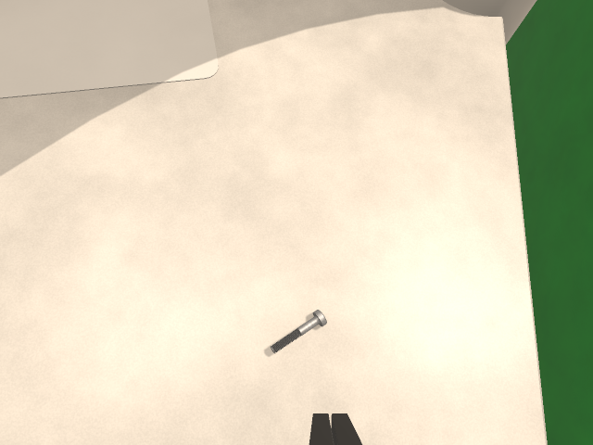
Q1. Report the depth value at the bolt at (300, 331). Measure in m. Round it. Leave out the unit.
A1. 0.2

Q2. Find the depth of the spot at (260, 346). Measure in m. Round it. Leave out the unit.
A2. 0.21

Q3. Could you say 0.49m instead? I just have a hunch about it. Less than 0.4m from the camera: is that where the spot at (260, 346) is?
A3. Yep.

